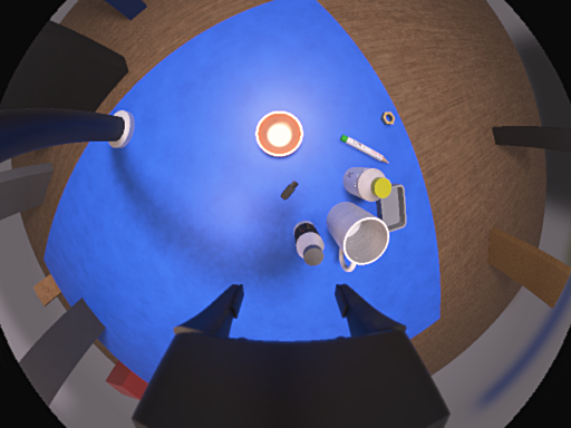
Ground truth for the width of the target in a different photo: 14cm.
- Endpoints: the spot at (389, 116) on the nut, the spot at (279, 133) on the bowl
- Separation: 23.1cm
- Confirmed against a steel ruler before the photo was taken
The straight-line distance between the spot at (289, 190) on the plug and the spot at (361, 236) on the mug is 16.7cm.
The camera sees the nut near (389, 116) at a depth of 31.4cm.
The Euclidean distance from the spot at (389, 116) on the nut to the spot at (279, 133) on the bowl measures 23.1cm.
